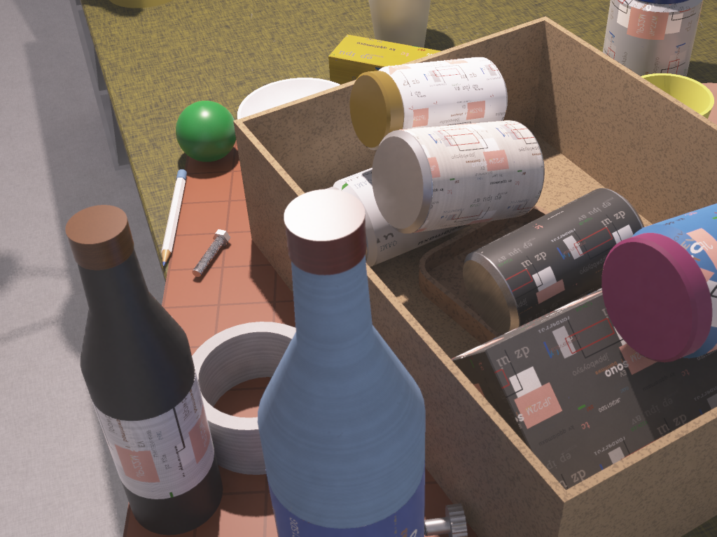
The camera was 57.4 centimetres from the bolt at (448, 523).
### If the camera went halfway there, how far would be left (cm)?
28.7

